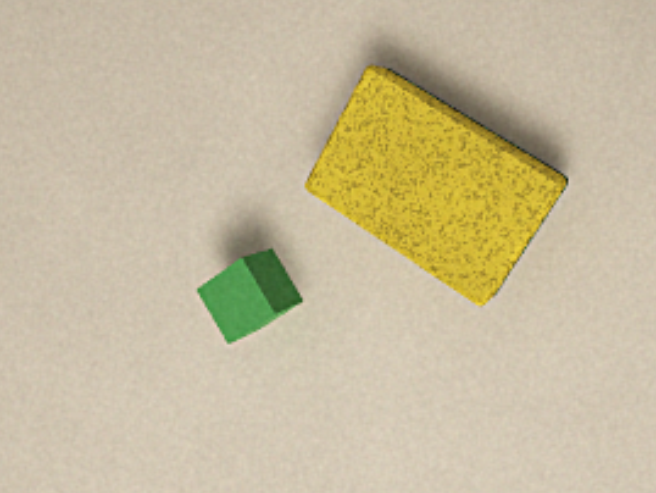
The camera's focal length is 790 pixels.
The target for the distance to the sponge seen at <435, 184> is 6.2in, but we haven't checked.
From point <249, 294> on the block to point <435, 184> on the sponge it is 4.1in.
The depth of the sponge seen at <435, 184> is 13.6in.
